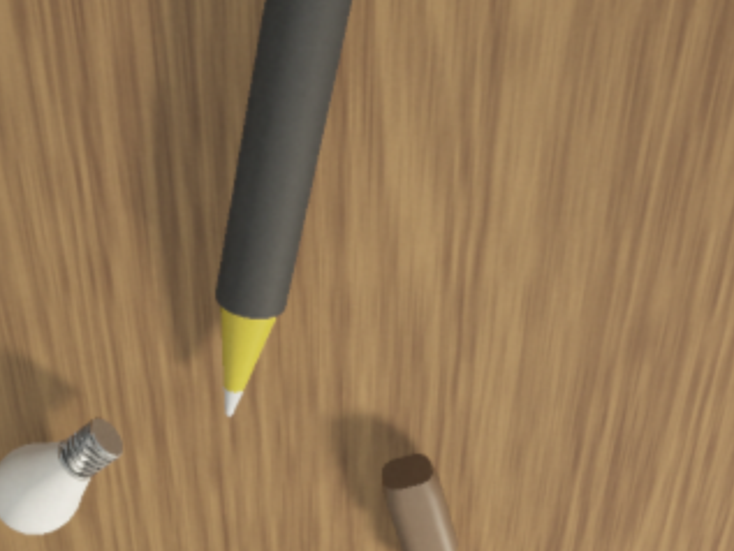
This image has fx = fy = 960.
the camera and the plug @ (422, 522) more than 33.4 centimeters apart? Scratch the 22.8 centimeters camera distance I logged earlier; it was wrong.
no
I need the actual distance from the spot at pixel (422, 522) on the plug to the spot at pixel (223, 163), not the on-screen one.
11.1 centimeters
